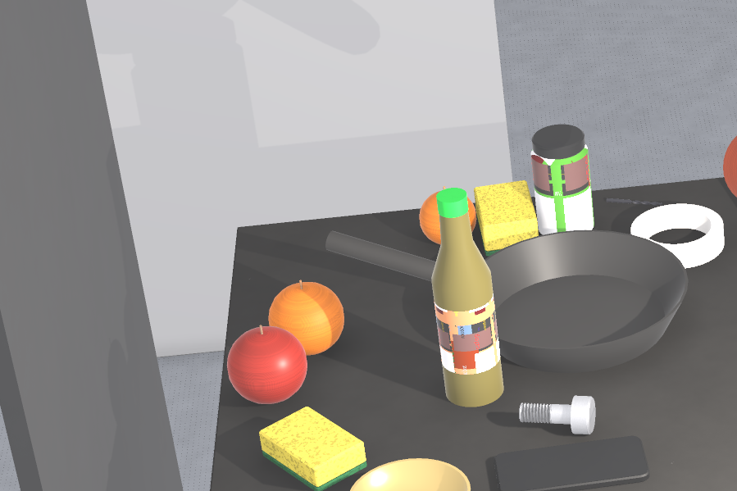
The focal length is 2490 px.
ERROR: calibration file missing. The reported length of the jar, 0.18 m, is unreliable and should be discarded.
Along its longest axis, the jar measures 0.12 m.
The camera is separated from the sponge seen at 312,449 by 2.45 m.
